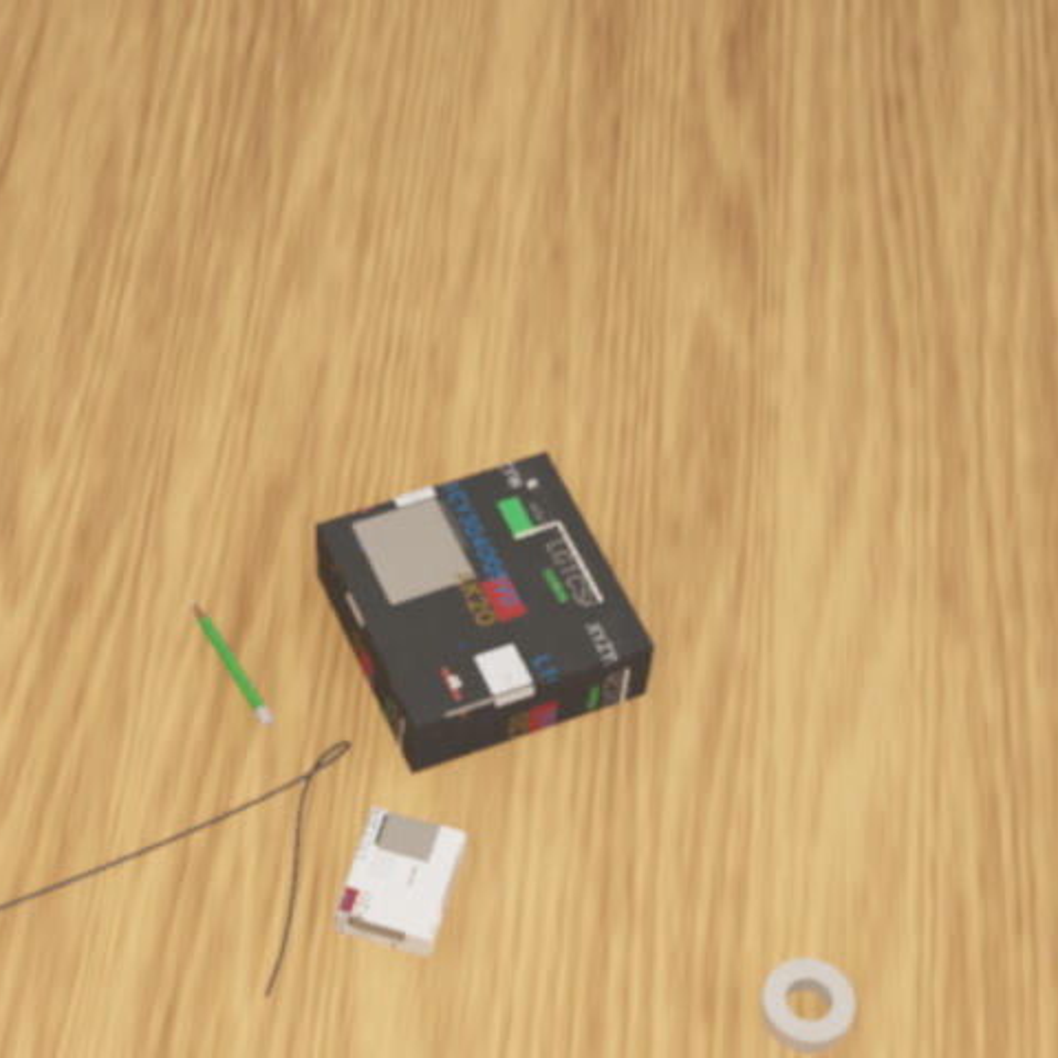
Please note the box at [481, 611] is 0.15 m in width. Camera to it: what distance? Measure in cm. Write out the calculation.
Real span = 15.0 cm, as given
Edge pixels: (352, 653), (609, 564)
Span in pixels = √((609 - 352)² + (653 - 564)²) = 272 px
Focal length ≈ 2660 px
Depth = focal length × real span / span in pixels = 2660 × 15.0 / 272 = 146.7 cm
